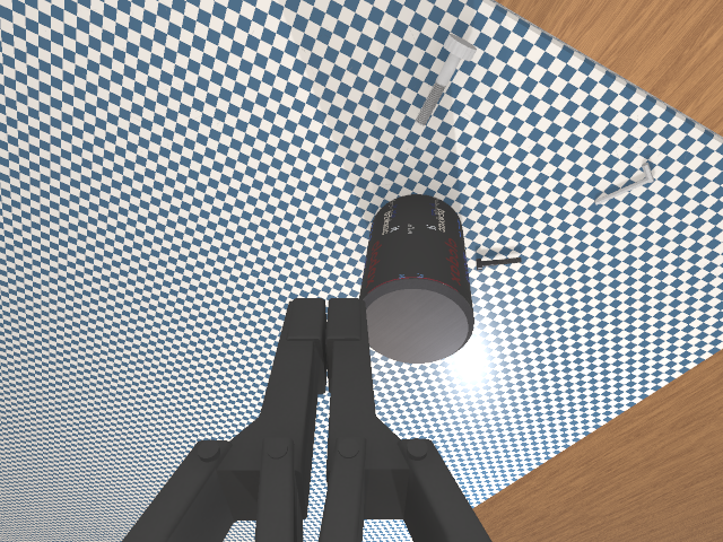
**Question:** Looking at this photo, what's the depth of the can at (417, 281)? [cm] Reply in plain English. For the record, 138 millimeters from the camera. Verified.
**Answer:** The can at (417, 281) is at a depth of 13.8 centimetres.

